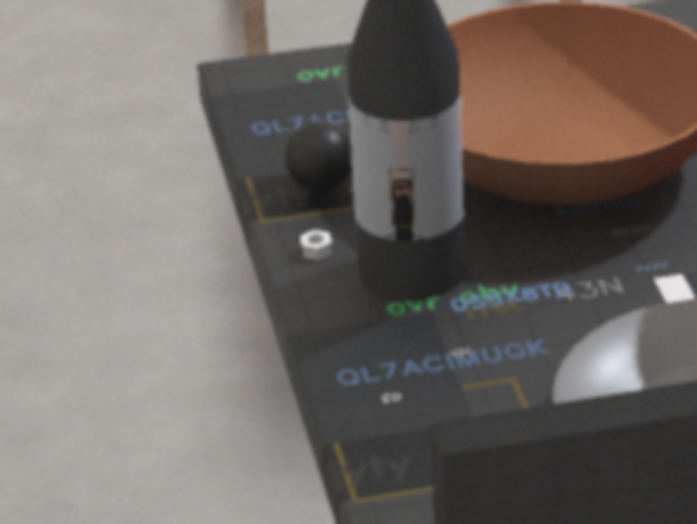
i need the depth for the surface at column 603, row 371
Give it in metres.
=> about 1.44 m
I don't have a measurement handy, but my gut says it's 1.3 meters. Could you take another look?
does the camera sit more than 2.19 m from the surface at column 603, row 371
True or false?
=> false
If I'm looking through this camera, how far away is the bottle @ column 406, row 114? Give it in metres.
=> about 1.46 m
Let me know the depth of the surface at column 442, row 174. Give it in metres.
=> about 1.49 m
